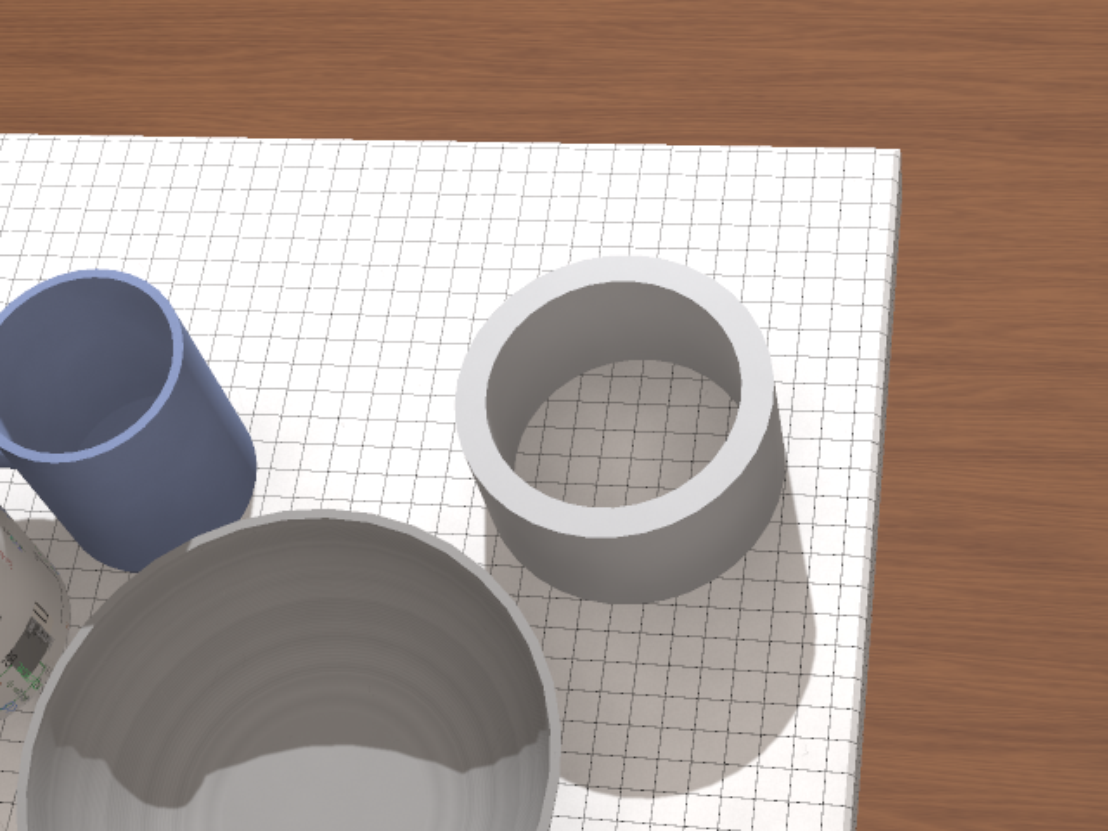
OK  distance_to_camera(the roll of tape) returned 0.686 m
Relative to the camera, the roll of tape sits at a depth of 0.686 m.
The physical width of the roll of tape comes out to 0.092 m.
